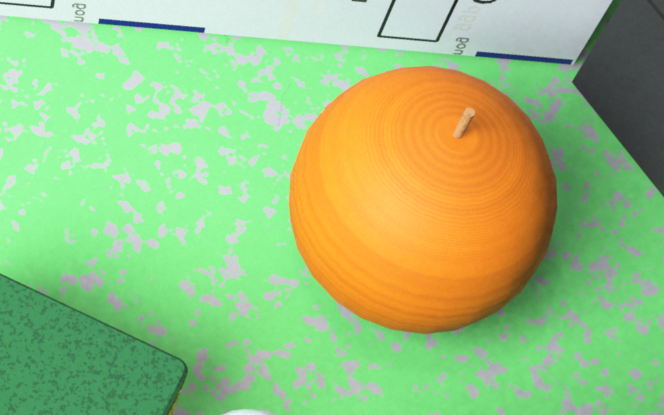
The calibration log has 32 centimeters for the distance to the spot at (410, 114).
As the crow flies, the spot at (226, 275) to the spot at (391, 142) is 5.2 centimeters.
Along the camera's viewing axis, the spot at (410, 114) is 32 centimeters out.
